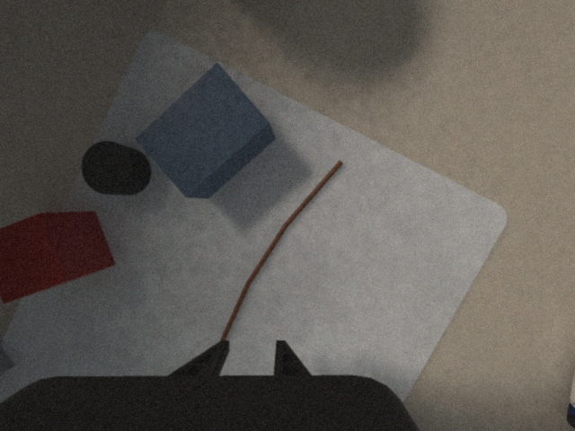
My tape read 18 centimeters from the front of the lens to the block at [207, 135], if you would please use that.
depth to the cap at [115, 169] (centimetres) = 20.4
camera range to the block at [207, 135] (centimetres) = 18
